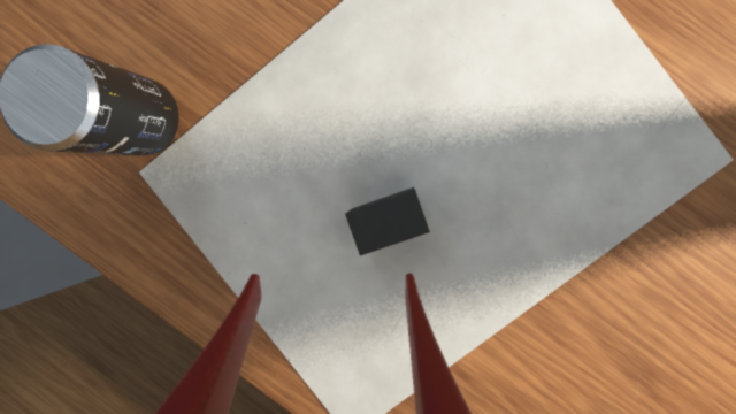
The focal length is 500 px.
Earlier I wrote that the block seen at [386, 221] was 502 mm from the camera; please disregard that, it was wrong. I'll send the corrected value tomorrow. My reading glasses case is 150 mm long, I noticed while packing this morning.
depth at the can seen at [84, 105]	310 mm.
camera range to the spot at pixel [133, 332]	956 mm.
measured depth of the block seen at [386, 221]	369 mm.
